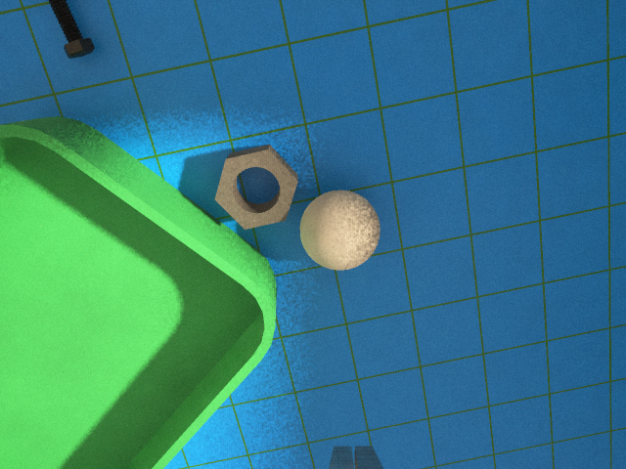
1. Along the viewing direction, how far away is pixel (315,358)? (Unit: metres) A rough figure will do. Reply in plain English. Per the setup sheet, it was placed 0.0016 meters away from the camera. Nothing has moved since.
I think there's been a mix-up: it looks like 0.31 meters, not 0.0016 meters.
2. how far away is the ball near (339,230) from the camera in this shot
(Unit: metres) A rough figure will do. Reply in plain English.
I'd estimate 0.24 meters.
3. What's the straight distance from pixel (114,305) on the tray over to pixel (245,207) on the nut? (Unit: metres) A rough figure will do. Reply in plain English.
0.1 meters or so.
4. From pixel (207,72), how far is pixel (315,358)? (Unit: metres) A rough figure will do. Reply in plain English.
I get 0.18 meters.
